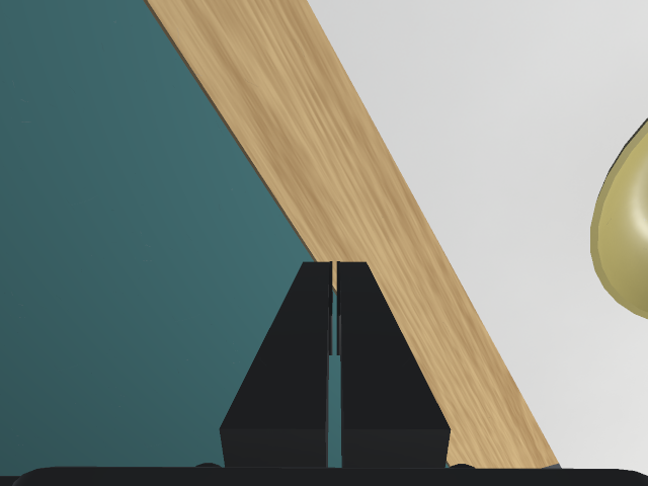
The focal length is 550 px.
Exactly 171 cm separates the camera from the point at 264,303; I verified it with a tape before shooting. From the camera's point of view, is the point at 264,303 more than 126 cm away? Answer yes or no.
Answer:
Yes
